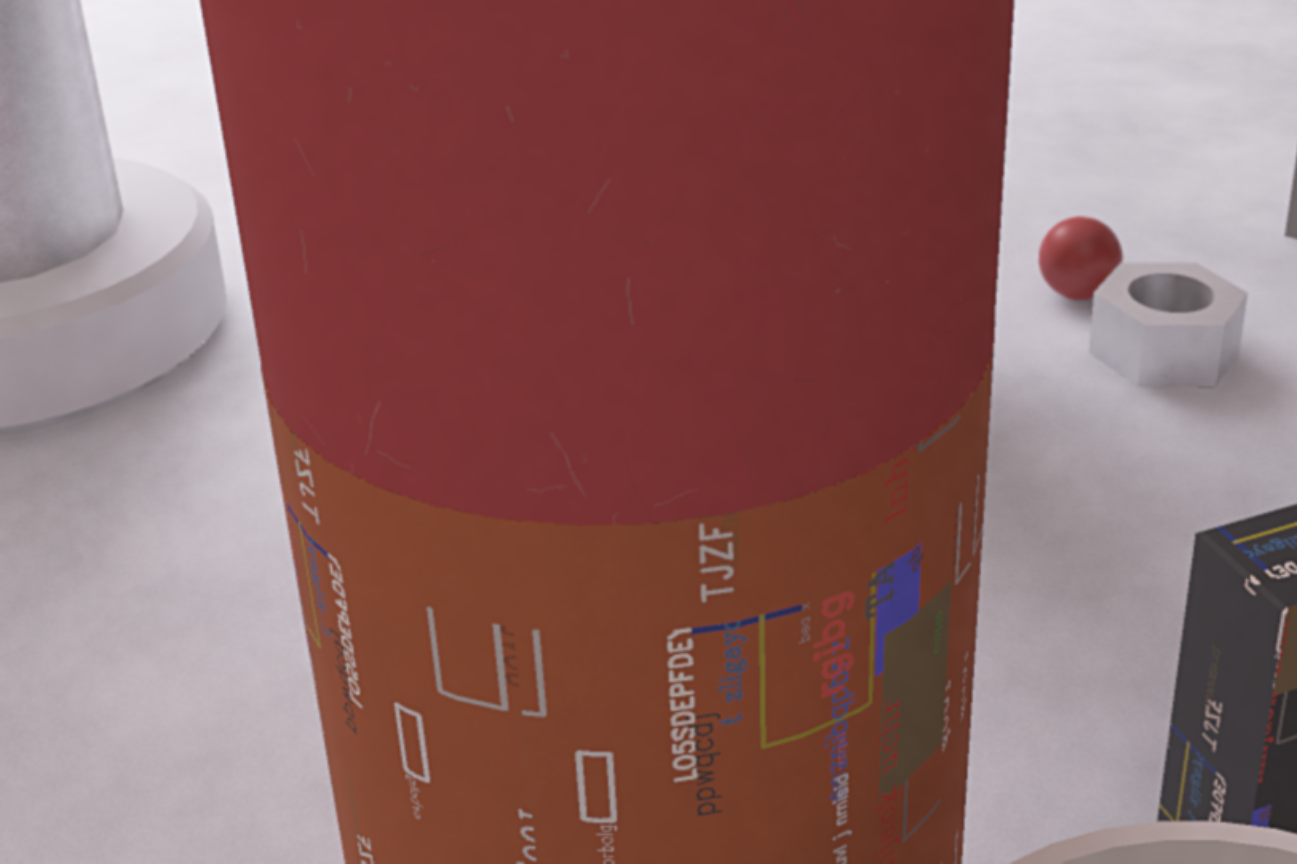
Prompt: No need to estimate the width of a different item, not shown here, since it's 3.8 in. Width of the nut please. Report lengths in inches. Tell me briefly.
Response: I'd estimate 1.7 in.

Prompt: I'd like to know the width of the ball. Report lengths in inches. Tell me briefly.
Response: Just about 0.9 in.

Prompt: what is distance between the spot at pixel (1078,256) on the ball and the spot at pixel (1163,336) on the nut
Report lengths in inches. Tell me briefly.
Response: approx 1.9 in

